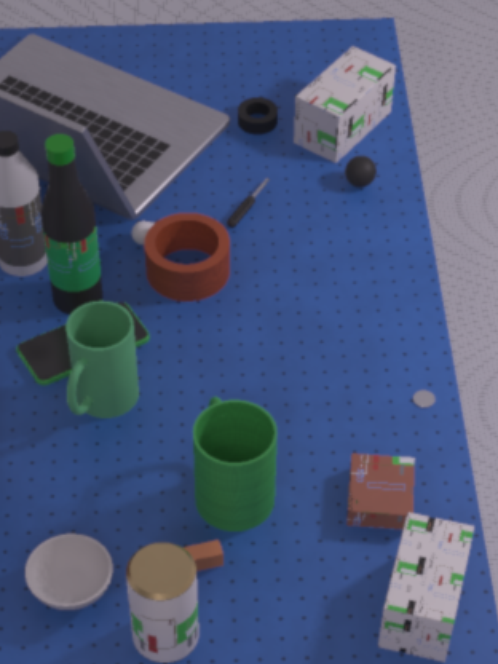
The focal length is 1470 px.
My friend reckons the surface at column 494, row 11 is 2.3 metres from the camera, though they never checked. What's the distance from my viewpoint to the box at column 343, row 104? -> approximately 1.9 metres
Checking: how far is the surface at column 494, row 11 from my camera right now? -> approximately 3.24 metres
